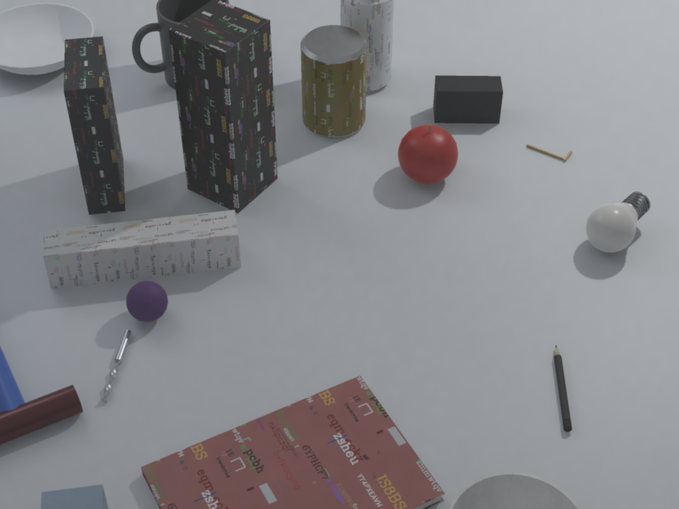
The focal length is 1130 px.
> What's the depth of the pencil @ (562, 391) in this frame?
about 1.024 meters
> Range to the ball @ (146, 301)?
about 1.068 meters
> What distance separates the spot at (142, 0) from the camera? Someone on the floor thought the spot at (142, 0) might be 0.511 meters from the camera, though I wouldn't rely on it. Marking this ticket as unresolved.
about 1.519 meters
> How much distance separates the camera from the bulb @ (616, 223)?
about 1.132 meters
